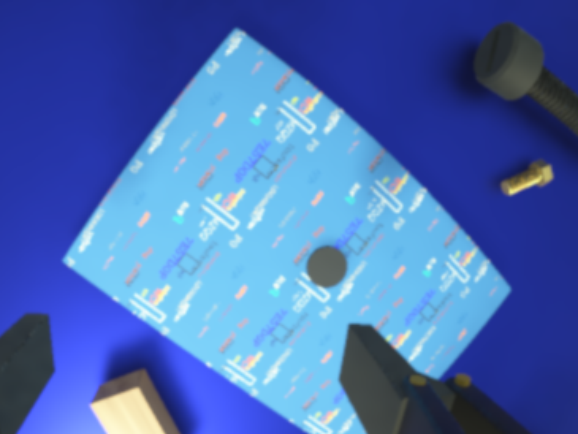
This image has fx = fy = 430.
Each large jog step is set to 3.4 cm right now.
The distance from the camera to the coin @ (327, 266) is 20.3 cm.
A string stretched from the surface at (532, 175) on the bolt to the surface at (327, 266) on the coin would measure 13.3 cm.
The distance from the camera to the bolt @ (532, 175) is 22.2 cm.
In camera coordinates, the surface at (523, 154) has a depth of 23 cm.
